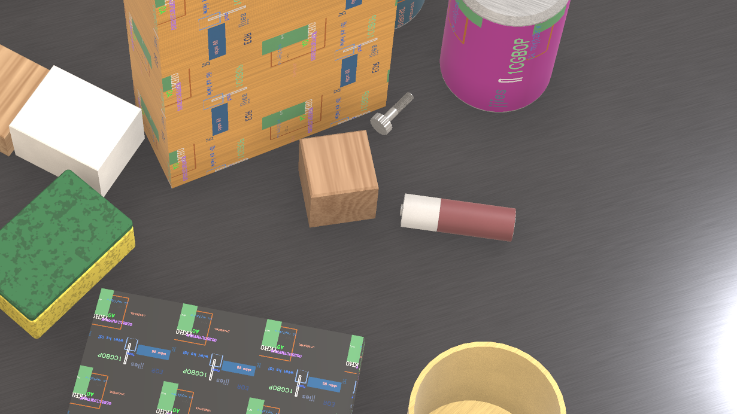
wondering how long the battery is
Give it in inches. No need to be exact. 3 in.
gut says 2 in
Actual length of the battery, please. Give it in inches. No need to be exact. 3 in.
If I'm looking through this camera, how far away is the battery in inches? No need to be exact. 45 in.
